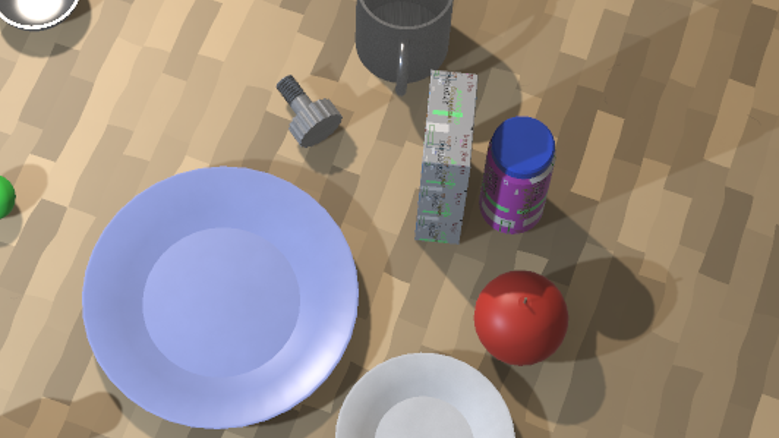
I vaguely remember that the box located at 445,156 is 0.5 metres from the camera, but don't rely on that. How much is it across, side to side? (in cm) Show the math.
Distance from the camera ≈ 168.8 cm
Endpoints: (424, 155), (471, 159)
Apparent size = √((471 - 424)² + (159 - 155)²) = 47 px
Focal length ≈ 2000 px
Actual size = distance from the camera × apparent size / focal length = 168.8 × 47 / 2000 = 4.0 cm
